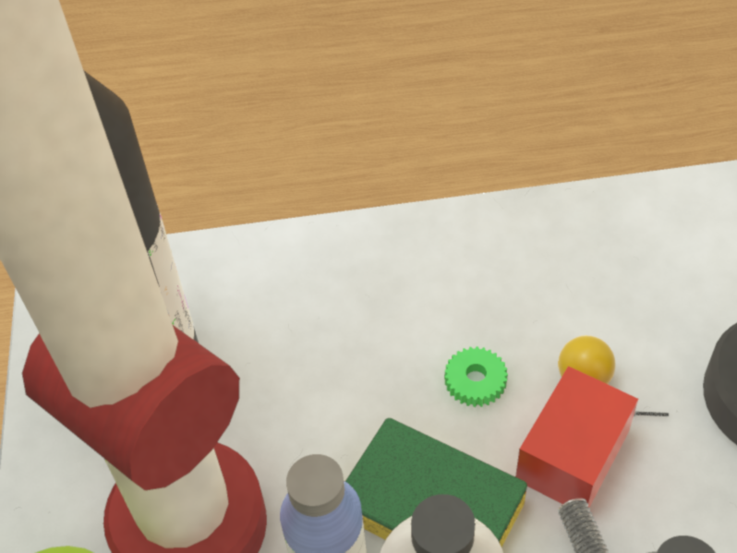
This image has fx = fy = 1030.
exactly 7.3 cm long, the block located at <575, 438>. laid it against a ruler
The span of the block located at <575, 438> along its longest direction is 7.3 cm.
